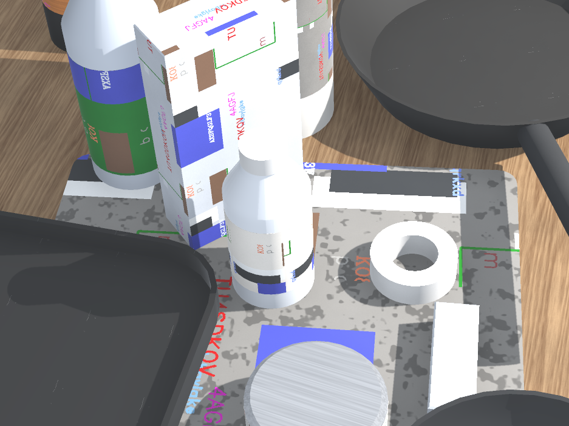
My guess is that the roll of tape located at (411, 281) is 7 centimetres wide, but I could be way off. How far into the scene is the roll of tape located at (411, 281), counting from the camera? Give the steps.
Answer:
Actual size ≈ 5.6 cm
Edge pixels: (370, 263), (456, 263)
Size in pixels = 456 − 370 = 86 px
Focal length ≈ 1170 px
Distance = focal length × actual size ÷ size in pixels = 1170 × 5.6 ÷ 86 = 76.2 cm
